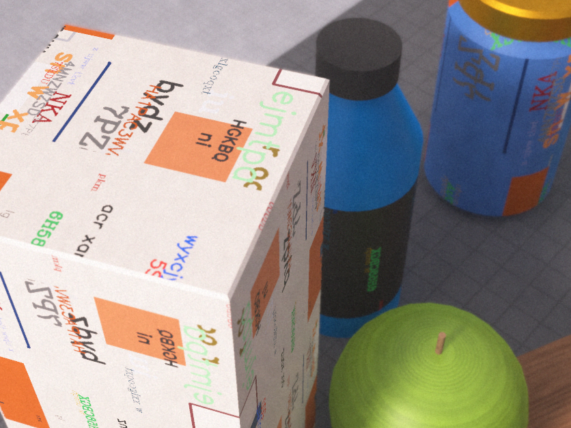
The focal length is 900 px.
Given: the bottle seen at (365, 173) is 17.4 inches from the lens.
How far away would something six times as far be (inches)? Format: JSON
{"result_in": 104.4}

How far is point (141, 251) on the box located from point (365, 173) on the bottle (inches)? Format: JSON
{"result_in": 8.2}

